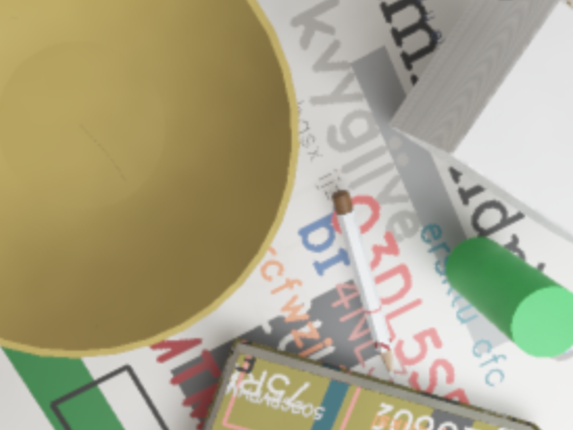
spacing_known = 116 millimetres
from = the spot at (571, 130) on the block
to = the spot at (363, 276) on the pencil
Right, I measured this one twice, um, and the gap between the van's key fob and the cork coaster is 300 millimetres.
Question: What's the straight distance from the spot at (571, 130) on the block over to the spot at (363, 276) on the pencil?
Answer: 116 millimetres.

